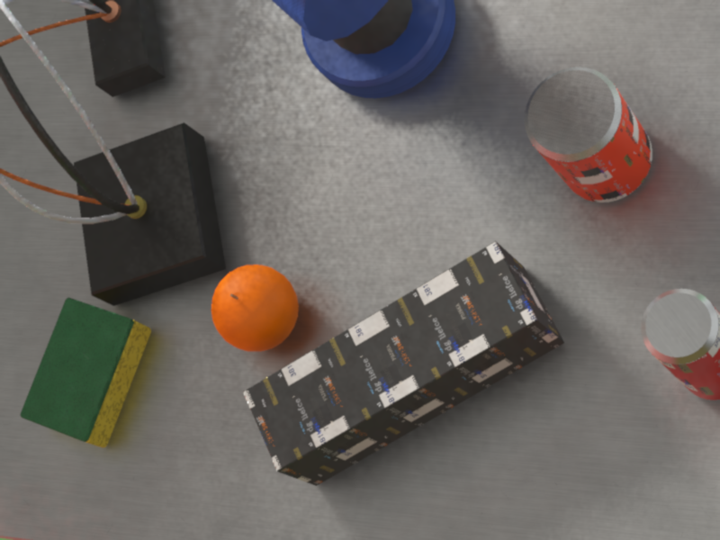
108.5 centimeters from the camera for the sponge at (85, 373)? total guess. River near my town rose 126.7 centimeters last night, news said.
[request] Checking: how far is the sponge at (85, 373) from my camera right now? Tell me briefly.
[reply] The range from the camera to the sponge at (85, 373) is 141.7 centimeters.
